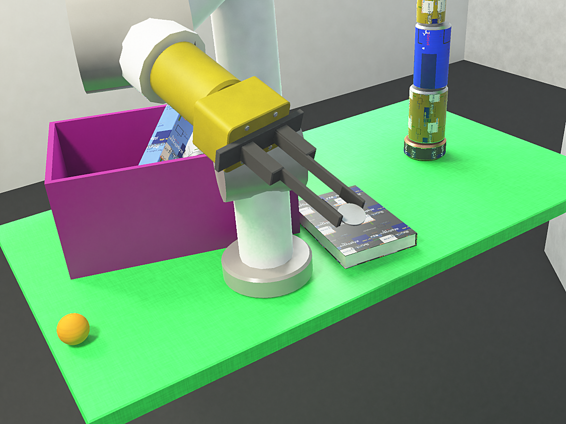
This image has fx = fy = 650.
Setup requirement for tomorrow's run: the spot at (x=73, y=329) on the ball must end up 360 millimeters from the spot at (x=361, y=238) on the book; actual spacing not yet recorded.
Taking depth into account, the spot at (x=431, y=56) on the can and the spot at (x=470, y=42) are 3652 millimeters apart.
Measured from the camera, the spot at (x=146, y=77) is 621 millimeters away.
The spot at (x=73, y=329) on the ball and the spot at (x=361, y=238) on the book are 451 millimeters apart.
